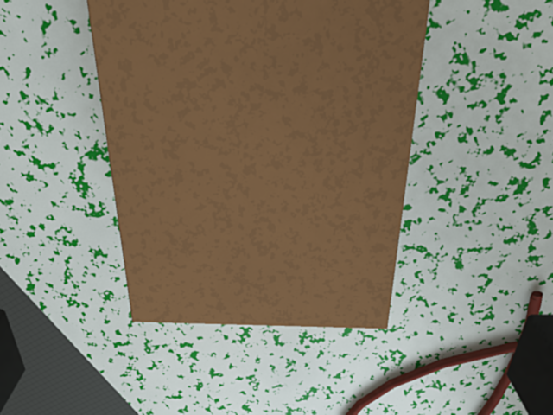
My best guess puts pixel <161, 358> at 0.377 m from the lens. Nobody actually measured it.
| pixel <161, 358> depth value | 0.271 m |
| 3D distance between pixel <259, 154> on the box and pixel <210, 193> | 0.024 m |
